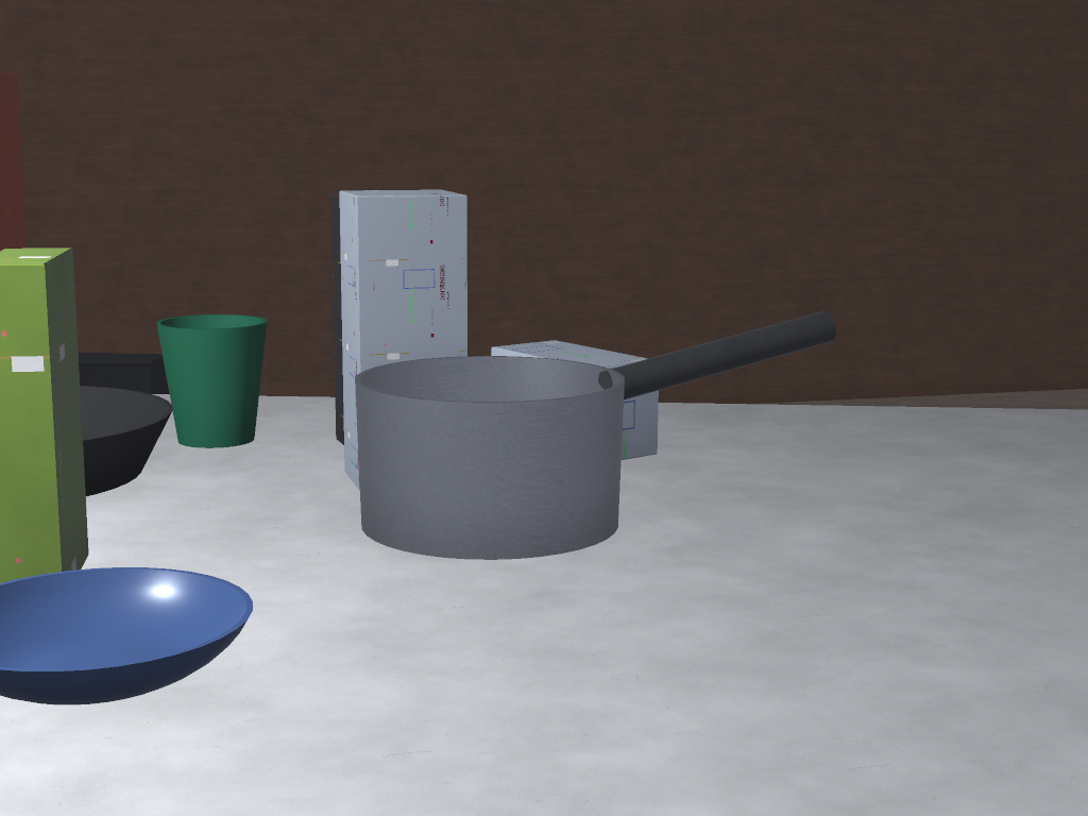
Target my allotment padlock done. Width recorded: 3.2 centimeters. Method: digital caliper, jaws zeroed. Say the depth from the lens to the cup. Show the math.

True size ≈ 7.1 cm
Edges: (167, 381), (259, 381)
Size in pixels = 259 - 167 = 92 px
Focal length ≈ 1530 px
Depth = focal length × true size / size in pixels = 1530 × 7.1 / 92 = 118.1 cm
